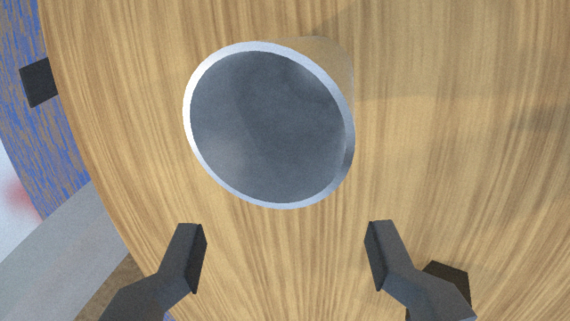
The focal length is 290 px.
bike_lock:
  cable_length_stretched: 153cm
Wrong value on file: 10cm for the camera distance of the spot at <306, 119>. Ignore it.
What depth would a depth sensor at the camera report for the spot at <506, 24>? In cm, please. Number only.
11.8
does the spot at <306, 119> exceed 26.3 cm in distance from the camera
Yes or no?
No
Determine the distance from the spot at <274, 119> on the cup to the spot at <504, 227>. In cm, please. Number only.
20.3
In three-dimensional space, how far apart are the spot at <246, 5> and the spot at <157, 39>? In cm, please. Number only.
8.2
